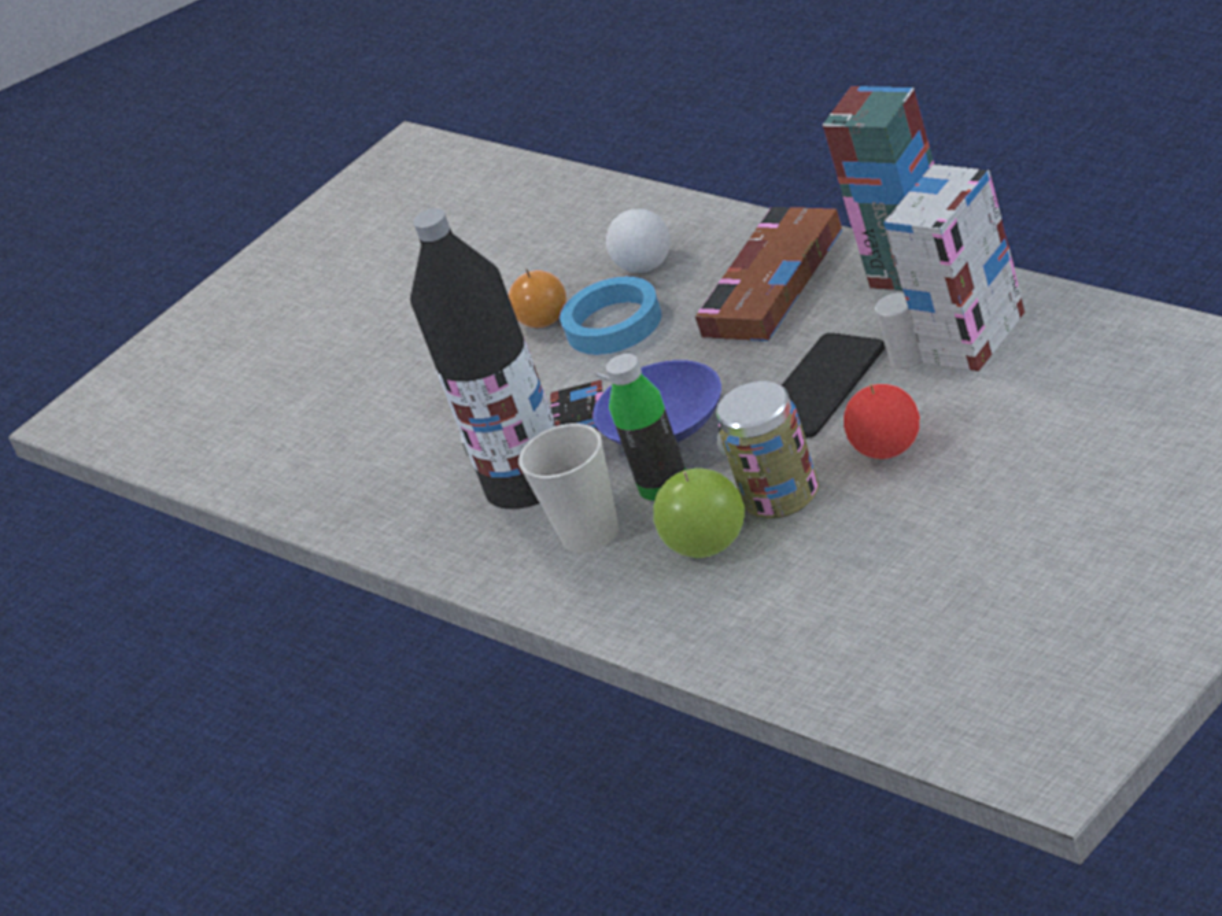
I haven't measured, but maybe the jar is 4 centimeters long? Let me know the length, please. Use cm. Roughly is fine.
13 centimeters

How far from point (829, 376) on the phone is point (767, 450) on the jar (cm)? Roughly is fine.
22 centimeters

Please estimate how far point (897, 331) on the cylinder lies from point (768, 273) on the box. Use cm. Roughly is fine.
22 centimeters

